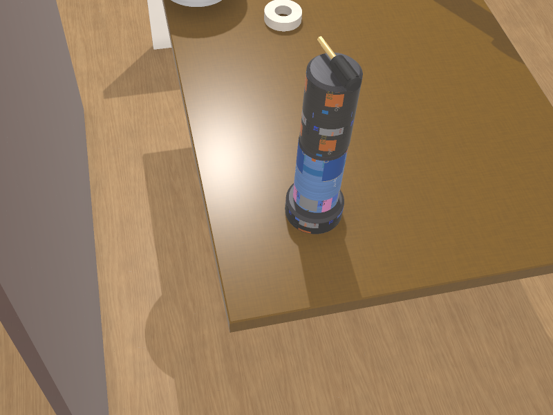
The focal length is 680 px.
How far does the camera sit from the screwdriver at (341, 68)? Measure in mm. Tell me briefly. The camera is 765 mm from the screwdriver at (341, 68).
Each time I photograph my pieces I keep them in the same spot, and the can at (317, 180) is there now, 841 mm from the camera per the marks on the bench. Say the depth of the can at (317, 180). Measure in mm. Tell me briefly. I'll go with the given 841 mm.
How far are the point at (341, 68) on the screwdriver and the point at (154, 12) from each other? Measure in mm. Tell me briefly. Straight line: 1297 mm.
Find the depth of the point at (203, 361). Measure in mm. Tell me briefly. 1410 mm.
